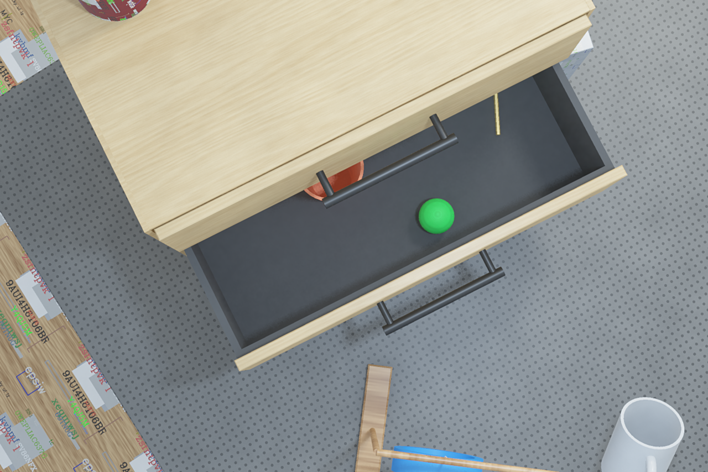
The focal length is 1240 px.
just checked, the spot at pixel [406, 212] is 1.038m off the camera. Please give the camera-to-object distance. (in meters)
1.038m
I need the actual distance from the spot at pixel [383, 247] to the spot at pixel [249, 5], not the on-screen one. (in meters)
0.271m
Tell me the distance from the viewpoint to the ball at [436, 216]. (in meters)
1.008m
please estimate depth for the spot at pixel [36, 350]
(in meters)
1.831m
